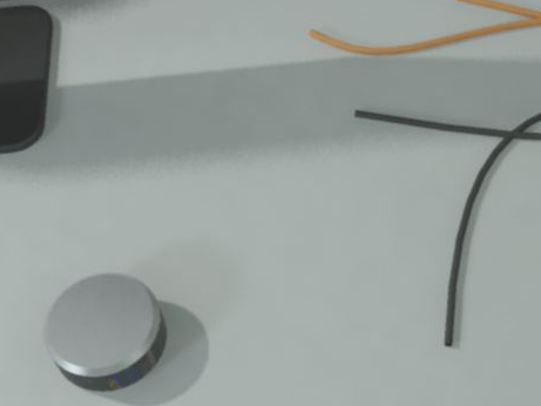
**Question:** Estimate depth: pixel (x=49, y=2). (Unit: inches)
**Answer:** 39 inches

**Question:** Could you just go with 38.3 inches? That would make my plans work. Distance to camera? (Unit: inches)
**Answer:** 39 inches

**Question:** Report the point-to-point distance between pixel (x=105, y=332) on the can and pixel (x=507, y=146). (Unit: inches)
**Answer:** 14.1 inches

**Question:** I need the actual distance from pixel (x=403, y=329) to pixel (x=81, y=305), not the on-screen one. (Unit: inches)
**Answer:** 9.3 inches

